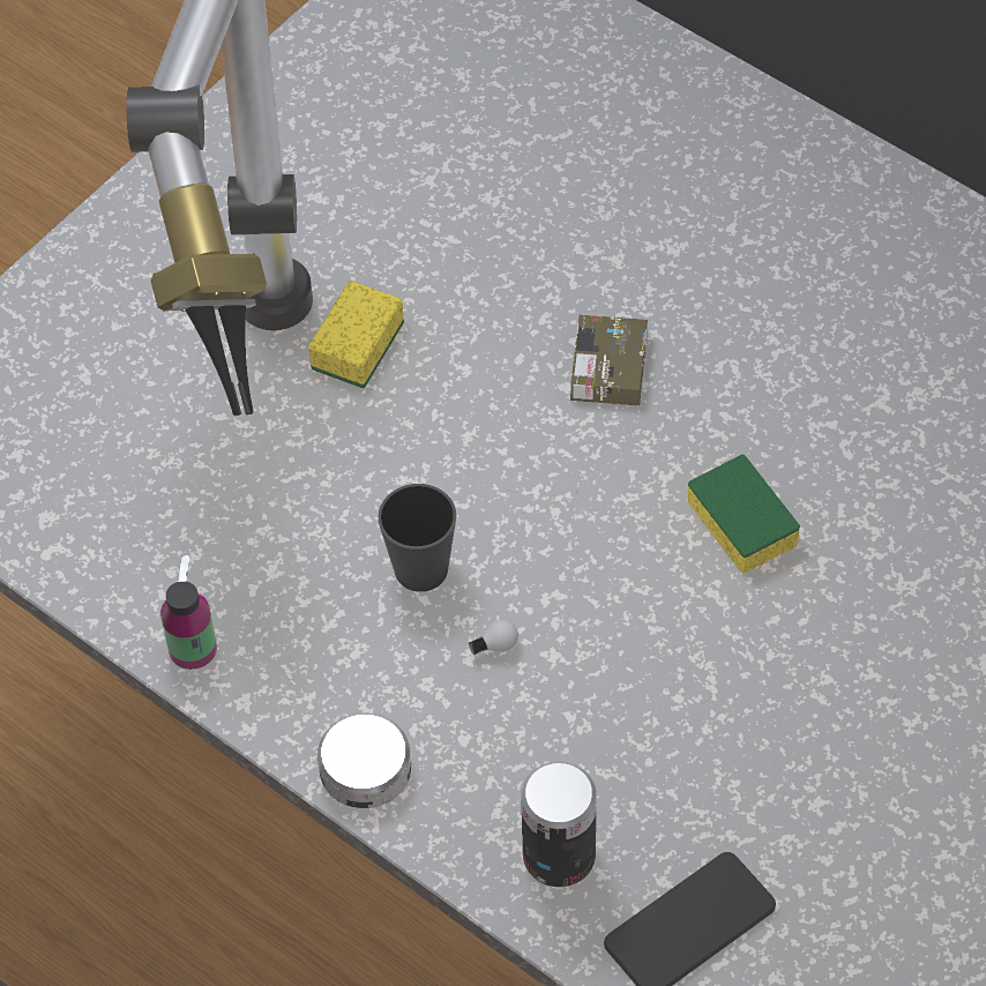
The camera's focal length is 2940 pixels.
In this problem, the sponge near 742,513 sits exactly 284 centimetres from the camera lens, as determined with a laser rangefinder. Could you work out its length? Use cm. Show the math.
Depth ~ 284.0 cm (from the question)
Edges: (710, 470), (775, 556)
Apparent span = sqrt((775 - 710)**2 + (556 - 470)**2) = 108 px
Physical span = depth * apparent span / focal length = 284.0 * 108 / 2940 = 10.4 cm
